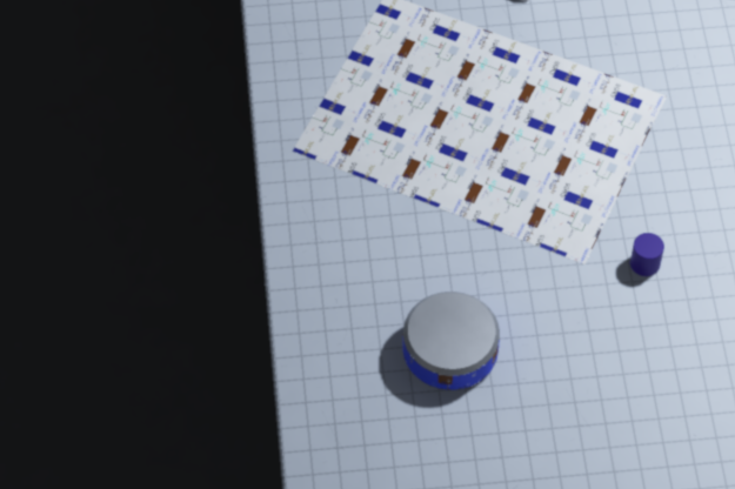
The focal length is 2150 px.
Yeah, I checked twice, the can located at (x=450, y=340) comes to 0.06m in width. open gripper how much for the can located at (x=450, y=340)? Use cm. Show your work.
Real span ≈ 6.0 cm (from the question)
So the width is 6.0 cm.
